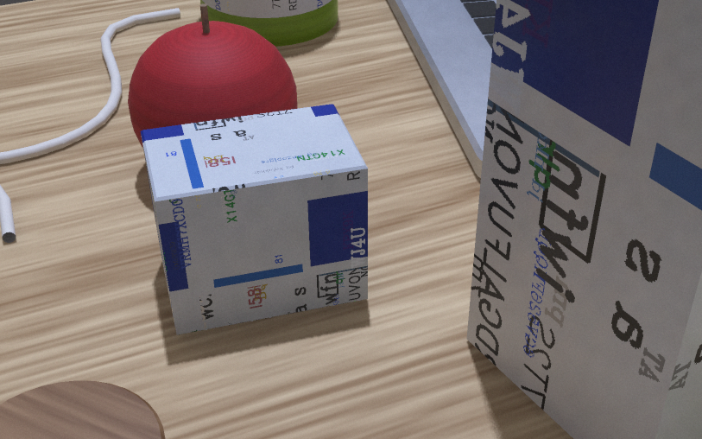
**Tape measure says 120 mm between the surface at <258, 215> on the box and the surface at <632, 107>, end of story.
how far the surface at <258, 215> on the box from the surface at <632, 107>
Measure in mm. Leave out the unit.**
120

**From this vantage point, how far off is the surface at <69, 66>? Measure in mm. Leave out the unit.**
451

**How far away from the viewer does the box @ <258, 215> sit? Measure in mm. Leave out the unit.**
283

